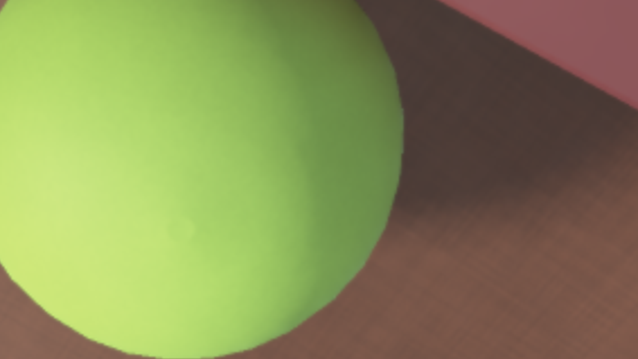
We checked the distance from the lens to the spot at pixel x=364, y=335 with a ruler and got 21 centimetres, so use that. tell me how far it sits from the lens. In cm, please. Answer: 21
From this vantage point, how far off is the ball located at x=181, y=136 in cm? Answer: 12
